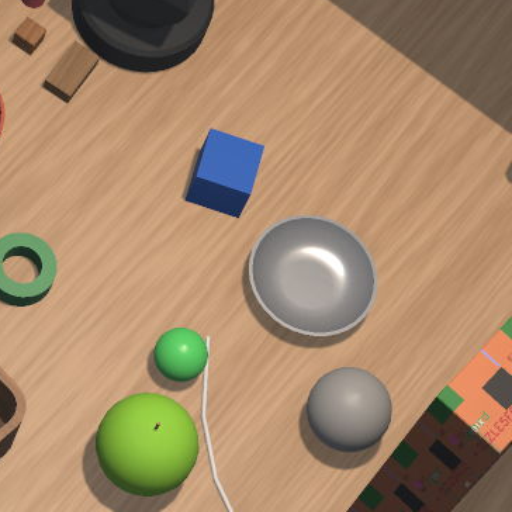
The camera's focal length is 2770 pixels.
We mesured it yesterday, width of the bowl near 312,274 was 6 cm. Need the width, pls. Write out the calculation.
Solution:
Actual size ≈ 6.0 cm (your figure)
So the width is 6.0 cm.
